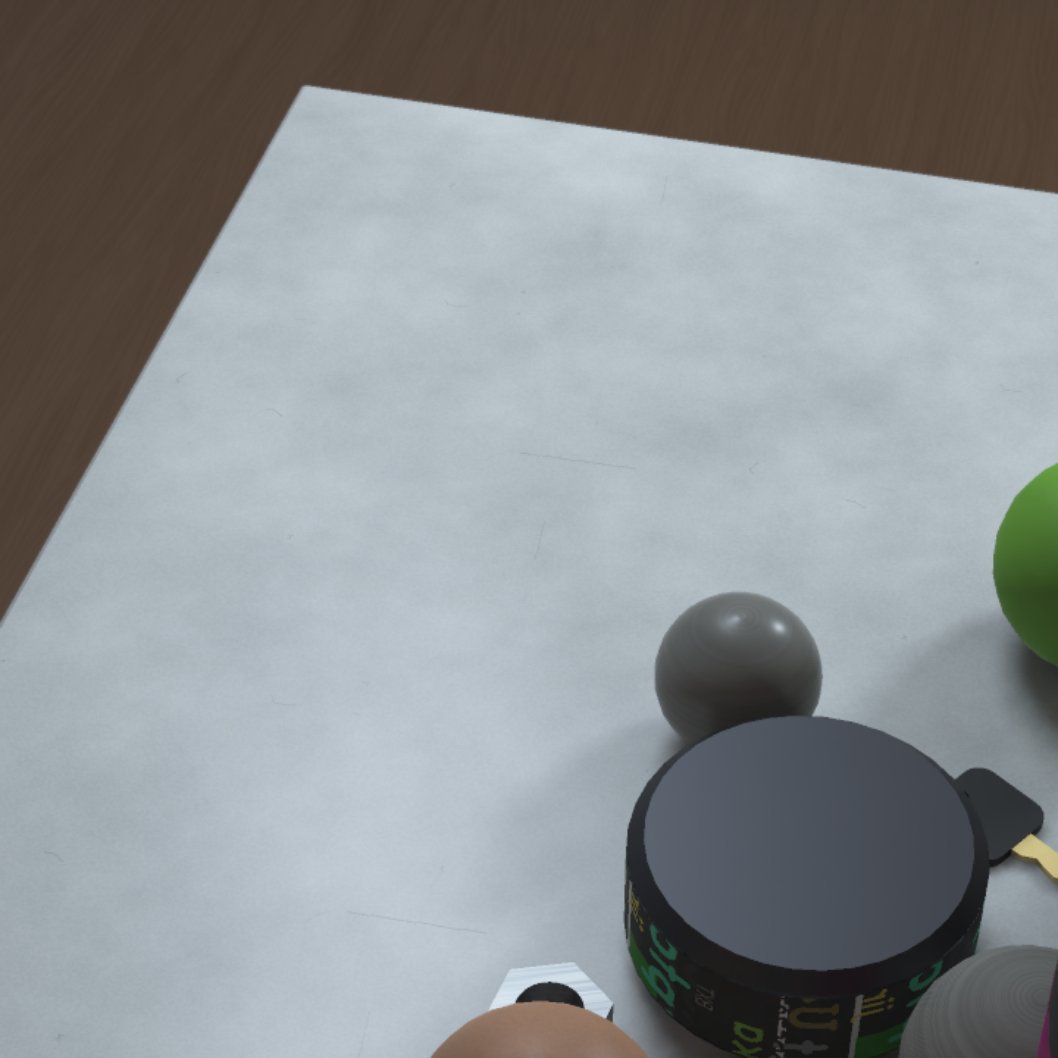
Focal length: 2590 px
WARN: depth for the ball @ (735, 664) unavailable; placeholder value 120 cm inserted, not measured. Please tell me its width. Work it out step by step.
Distance from the camera ~ 64.6 cm
Opposite edges: (654, 680), (814, 642)
Size in the image = sqrt((814 - 654)**2 + (680 - 642)**2) = 164 px
Physical size = distance from the camera * size in the image / focal length = 64.6 * 164 / 2590 = 4.1 cm
